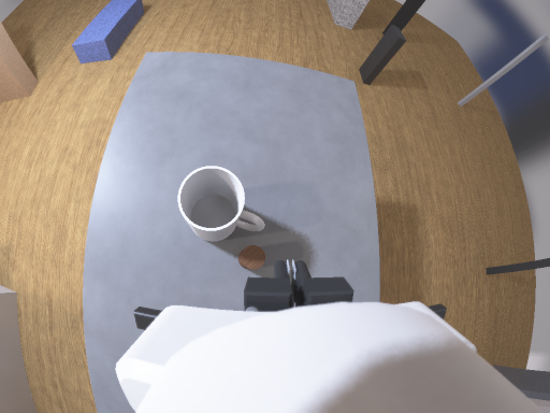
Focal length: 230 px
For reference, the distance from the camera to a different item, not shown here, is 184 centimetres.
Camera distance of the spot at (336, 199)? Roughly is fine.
Roughly 43 centimetres
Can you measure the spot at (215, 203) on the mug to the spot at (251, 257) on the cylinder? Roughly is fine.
Roughly 12 centimetres
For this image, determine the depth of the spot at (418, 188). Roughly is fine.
Roughly 145 centimetres
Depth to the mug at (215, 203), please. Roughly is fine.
Roughly 37 centimetres
